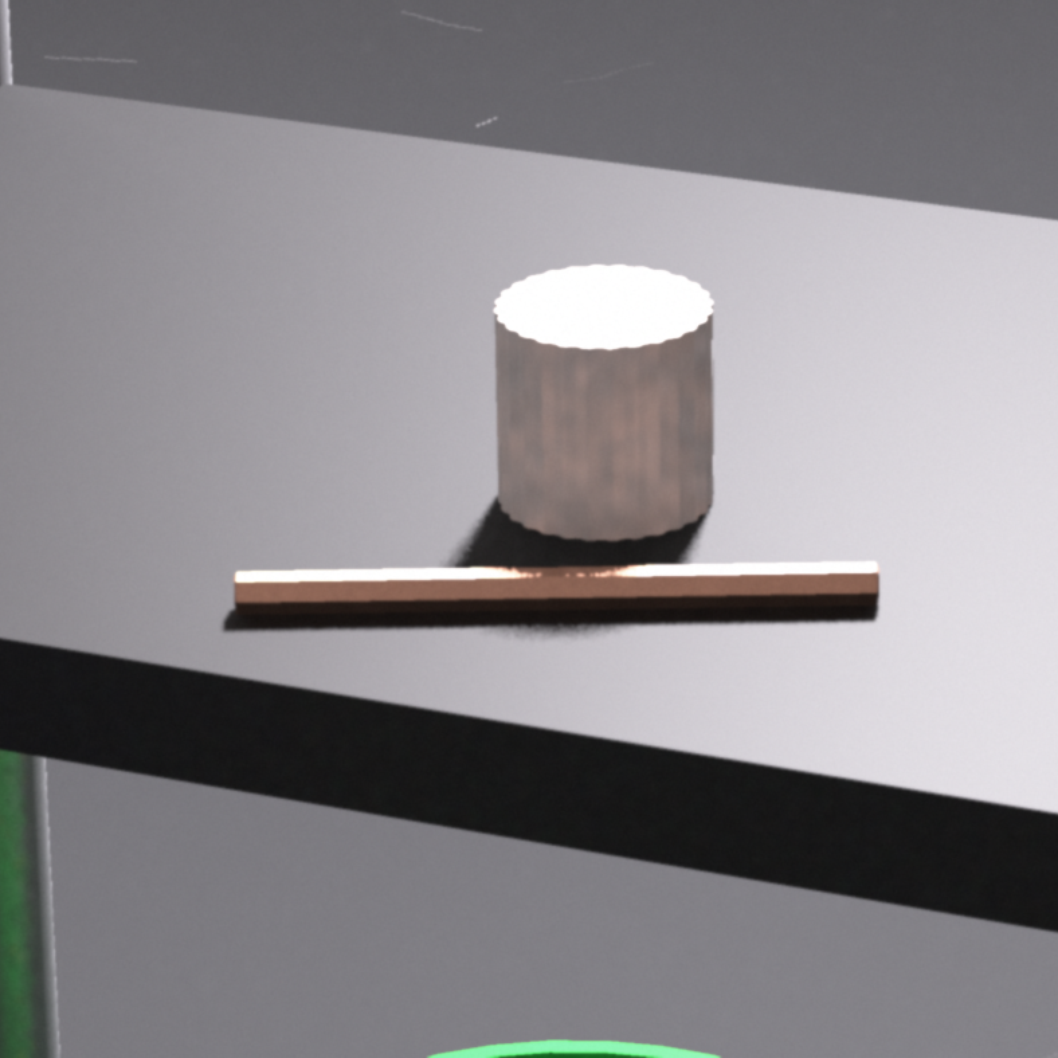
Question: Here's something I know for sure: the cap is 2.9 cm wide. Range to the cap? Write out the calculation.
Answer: True size ≈ 2.9 cm (given)
Edge pixels: (497, 404), (711, 402)
Size in the image = √((711 - 497)² + (404 - 402)²) = 214 px
Focal length ≈ 6960 px
Distance = focal length · true size / size in the image = 6960 · 2.9 / 214 = 94.3 cm
